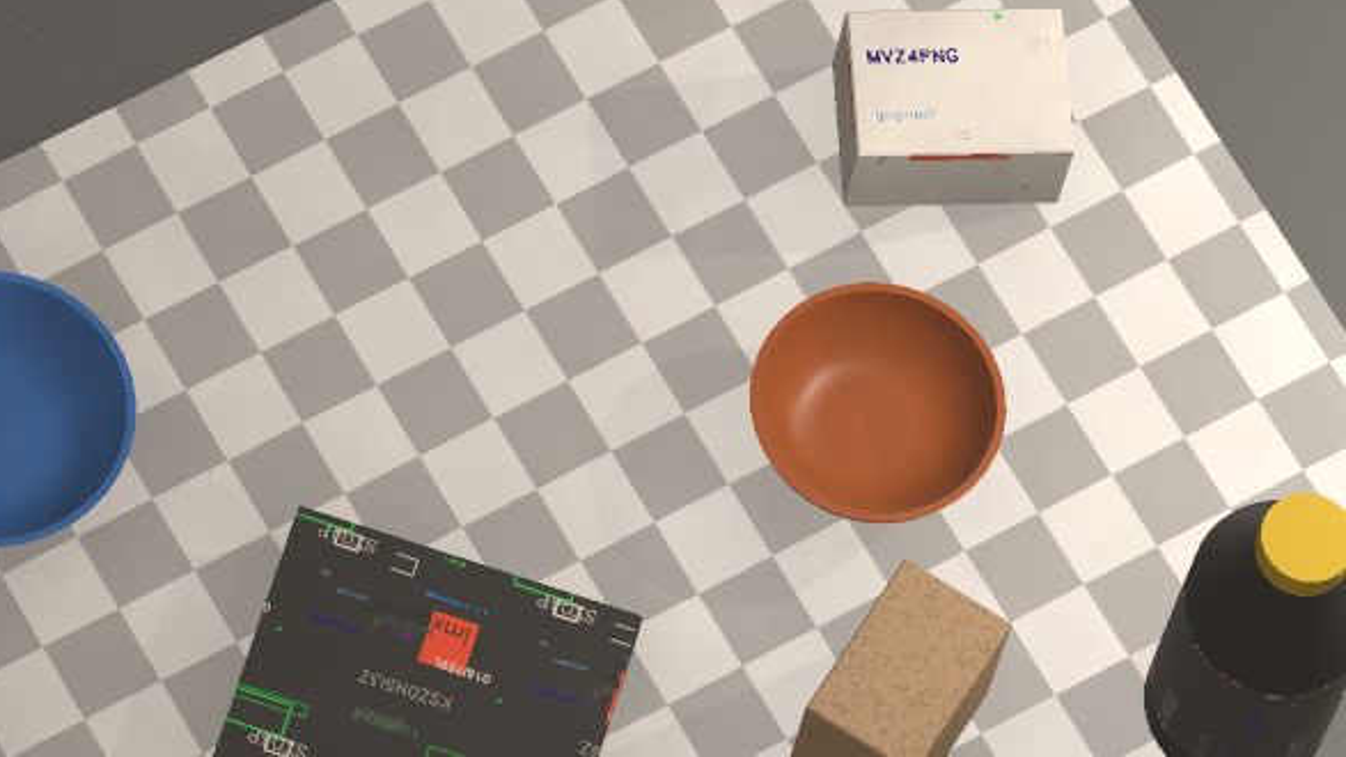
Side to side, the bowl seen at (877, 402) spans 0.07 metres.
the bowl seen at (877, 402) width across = 0.07 metres
